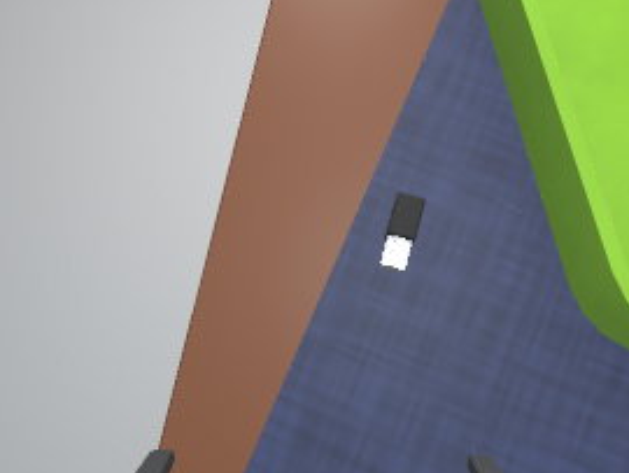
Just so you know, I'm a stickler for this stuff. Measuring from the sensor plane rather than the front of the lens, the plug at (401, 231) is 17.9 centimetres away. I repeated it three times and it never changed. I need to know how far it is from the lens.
17.9 centimetres
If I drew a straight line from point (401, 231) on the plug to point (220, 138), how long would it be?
96.8 centimetres
